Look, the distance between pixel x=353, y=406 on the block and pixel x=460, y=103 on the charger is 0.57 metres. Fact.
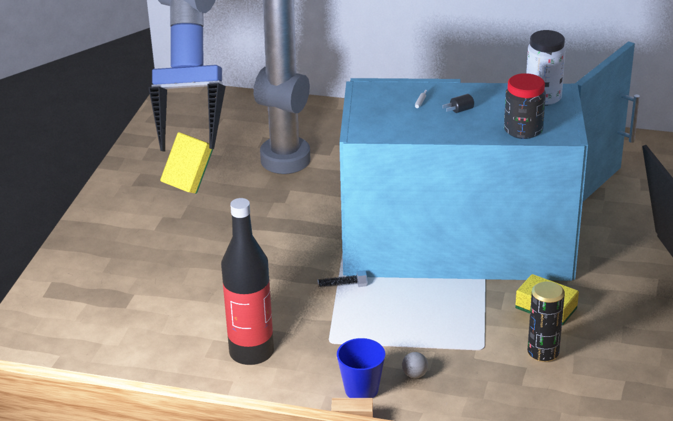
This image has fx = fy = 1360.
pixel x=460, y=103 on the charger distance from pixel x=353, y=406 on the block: 0.57 metres
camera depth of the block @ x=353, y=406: 2.11 metres
